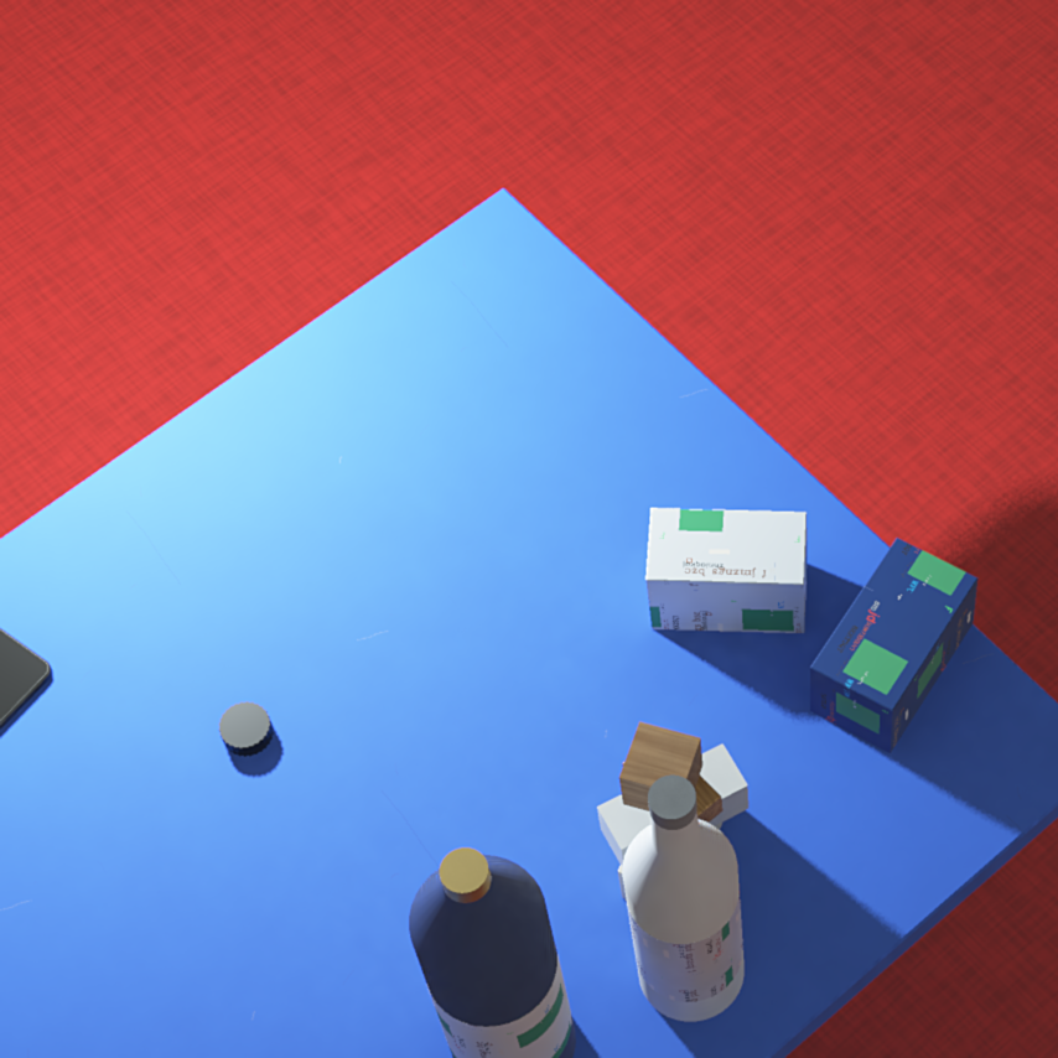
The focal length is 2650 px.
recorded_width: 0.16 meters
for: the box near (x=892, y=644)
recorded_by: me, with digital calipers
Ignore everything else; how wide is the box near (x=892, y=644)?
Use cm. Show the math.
Real size ≈ 16.0 cm, as given
So the width is 16.0 cm.
